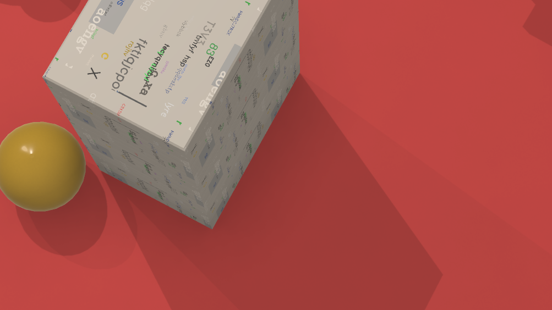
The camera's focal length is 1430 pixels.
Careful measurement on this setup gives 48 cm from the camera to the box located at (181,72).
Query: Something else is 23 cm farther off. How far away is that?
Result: 71 cm.
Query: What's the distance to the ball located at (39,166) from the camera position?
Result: 57.8 cm.
